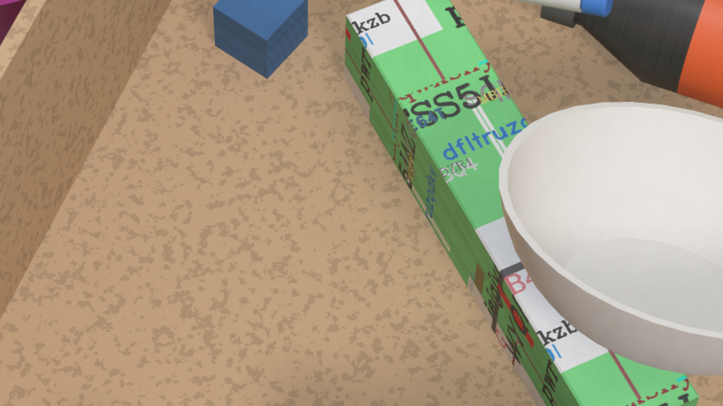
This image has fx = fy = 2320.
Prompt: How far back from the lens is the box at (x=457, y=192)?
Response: 83.7 centimetres

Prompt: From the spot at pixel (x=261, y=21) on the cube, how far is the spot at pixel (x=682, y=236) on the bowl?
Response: 18.6 centimetres

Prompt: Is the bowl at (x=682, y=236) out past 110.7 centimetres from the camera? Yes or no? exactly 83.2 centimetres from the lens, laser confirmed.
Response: no

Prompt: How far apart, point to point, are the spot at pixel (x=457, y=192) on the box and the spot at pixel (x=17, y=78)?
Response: 16.5 centimetres

